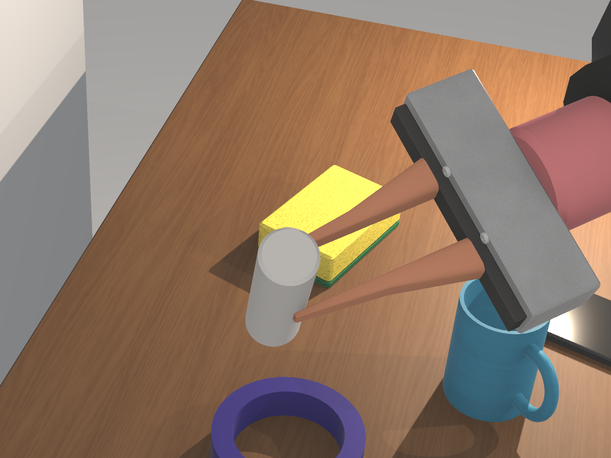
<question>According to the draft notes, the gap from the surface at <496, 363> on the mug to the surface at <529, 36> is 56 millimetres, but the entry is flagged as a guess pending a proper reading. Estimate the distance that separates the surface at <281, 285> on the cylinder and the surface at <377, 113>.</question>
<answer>750 millimetres.</answer>
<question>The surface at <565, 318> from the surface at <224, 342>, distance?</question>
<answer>268 millimetres.</answer>
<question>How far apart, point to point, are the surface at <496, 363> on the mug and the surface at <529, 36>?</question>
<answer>2571 millimetres.</answer>
